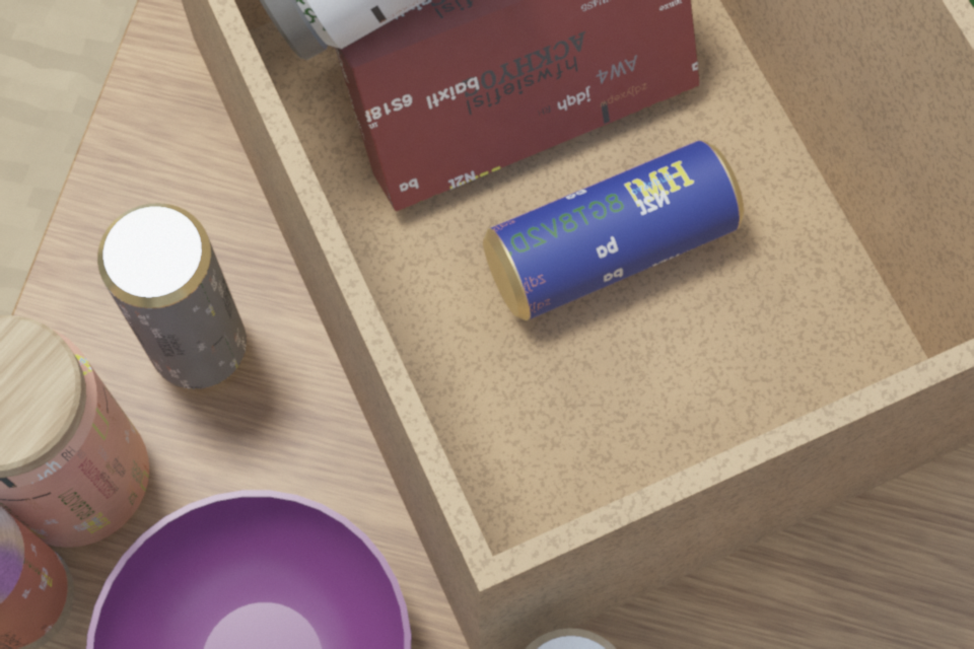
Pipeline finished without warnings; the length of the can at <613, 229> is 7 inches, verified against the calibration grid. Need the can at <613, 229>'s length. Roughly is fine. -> 7 inches
